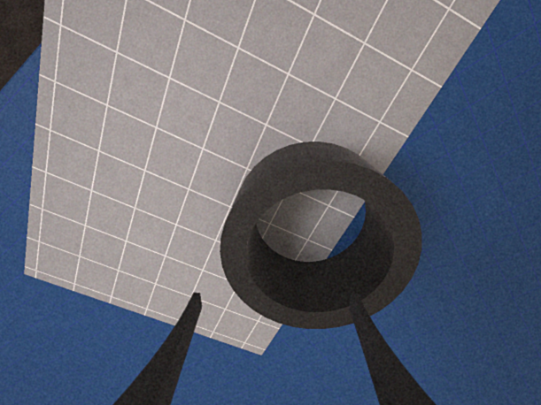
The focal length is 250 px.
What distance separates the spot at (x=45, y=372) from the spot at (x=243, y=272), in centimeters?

27.8

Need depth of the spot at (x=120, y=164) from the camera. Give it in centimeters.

16.6

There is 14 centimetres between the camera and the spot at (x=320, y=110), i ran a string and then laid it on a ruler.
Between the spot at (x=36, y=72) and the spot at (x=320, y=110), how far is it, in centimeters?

15.6

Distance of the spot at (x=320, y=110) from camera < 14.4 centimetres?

Yes

